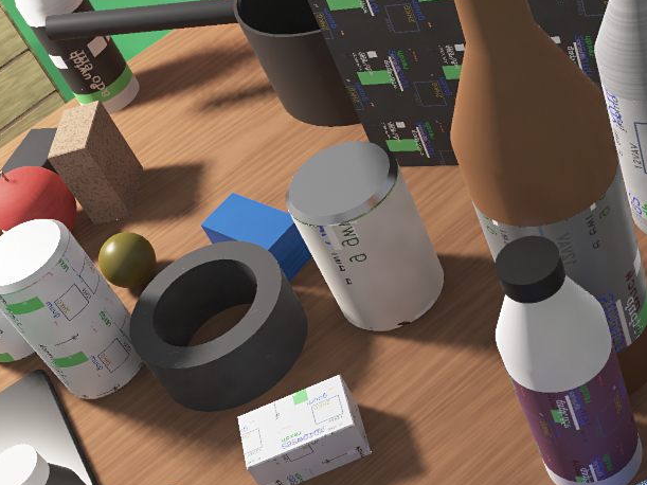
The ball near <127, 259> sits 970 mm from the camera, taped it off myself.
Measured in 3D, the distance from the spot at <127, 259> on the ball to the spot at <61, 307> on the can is 135 mm.
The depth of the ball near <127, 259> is 970 mm.
